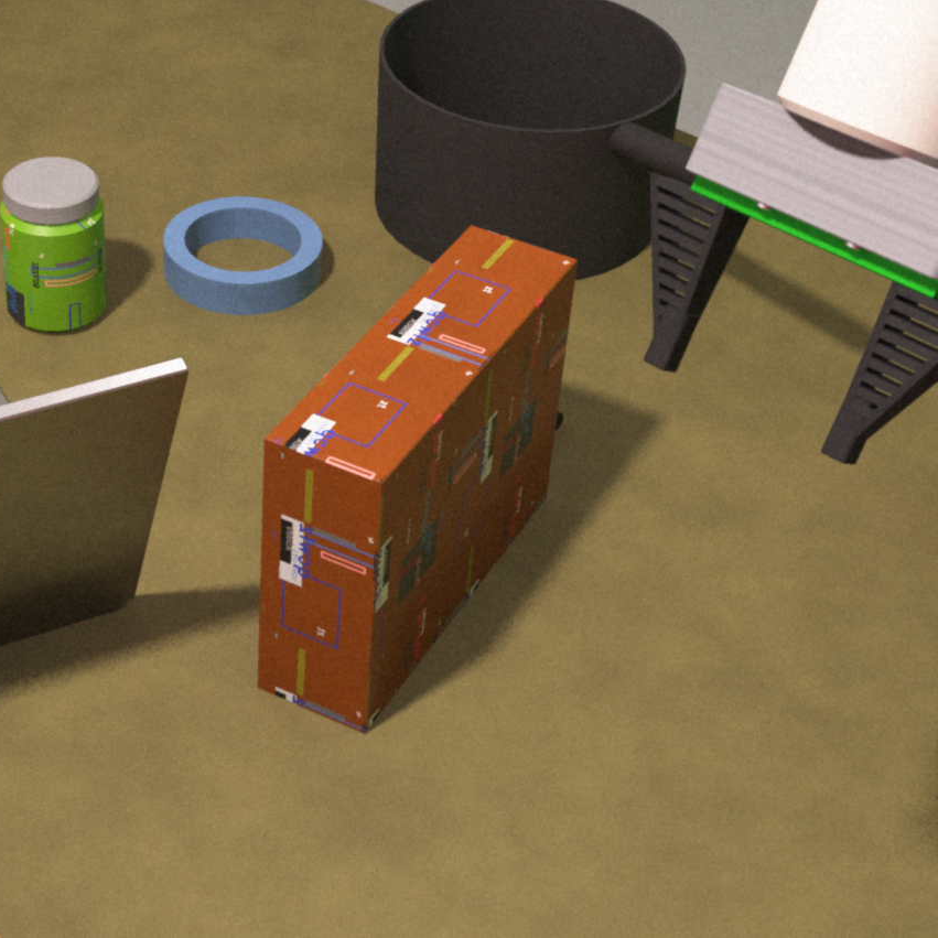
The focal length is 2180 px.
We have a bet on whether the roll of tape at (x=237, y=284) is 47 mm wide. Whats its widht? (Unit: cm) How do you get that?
Distance from the camera ≈ 139.3 cm
Endpoints: (163, 256), (321, 256)
Apparent span = 321 − 163 = 158 px
Actual span = distance from the camera × apparent span / focal length = 139.3 × 158 / 2180 = 10.1 cm
